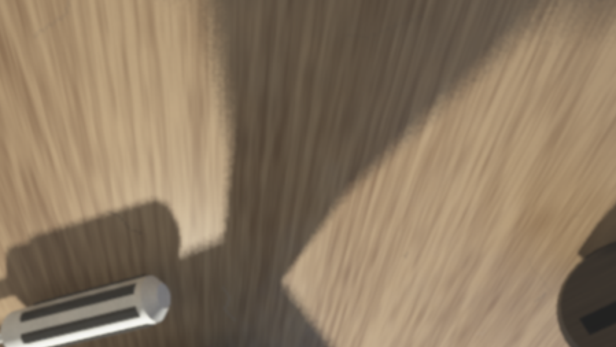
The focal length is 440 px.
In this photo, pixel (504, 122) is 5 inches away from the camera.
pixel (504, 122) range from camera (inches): 5
